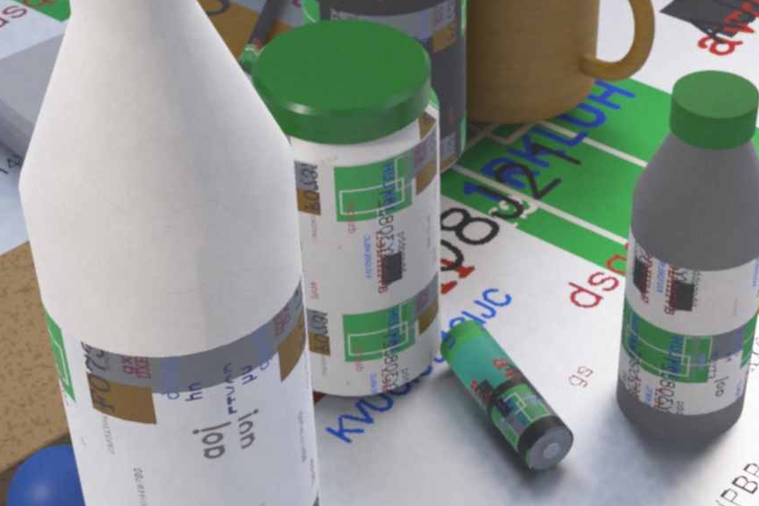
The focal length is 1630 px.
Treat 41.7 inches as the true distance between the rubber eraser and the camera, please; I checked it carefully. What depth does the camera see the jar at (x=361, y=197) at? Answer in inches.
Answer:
23 inches
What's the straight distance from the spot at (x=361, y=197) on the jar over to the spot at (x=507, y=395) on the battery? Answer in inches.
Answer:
3.9 inches
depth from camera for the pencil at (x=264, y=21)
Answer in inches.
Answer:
34 inches
